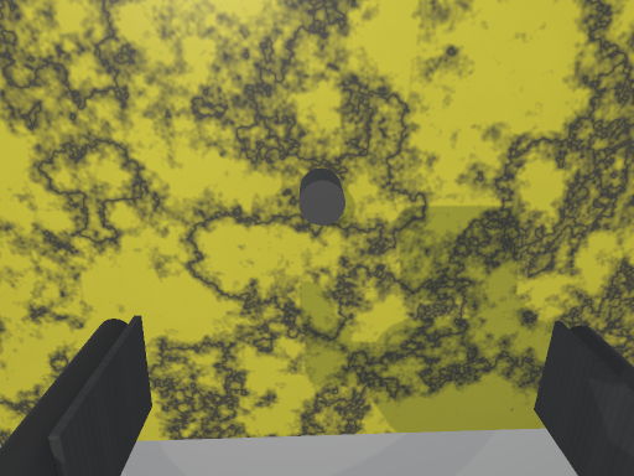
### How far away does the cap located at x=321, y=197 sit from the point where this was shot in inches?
8.1 in

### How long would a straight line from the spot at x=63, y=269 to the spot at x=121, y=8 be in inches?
5.4 in

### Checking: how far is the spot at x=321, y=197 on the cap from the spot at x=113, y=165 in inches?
4.2 in

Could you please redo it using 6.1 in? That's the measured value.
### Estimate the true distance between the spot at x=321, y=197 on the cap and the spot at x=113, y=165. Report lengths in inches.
6.1 in

